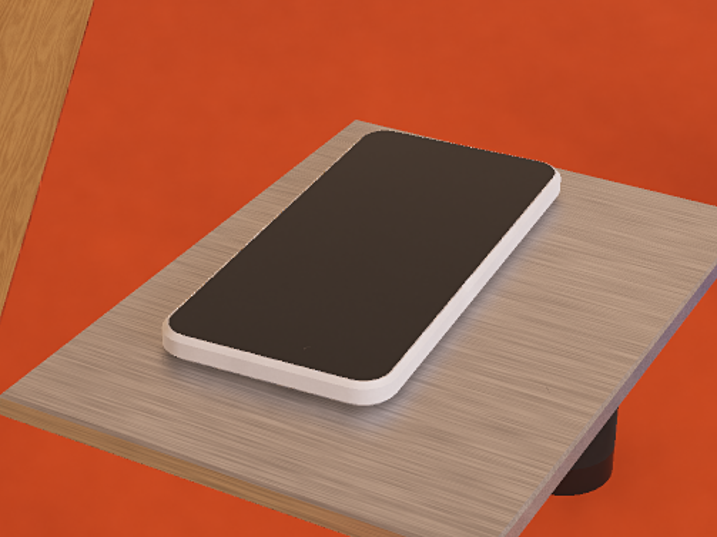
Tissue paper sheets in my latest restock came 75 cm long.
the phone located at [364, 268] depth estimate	57 cm
